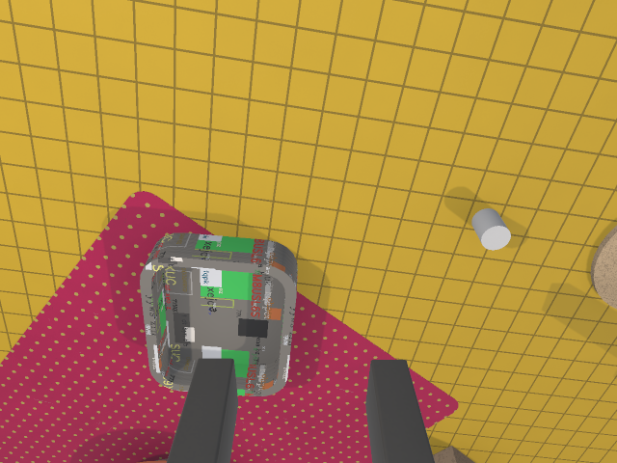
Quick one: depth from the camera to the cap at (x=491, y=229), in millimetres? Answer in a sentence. The cap at (x=491, y=229) is at a depth of 265 mm.
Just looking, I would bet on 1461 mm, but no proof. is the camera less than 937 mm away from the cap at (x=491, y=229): yes
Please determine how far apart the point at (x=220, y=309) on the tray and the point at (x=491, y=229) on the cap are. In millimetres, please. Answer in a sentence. In the real scene, the point at (x=220, y=309) on the tray and the point at (x=491, y=229) on the cap are separated by 175 mm, point to point.
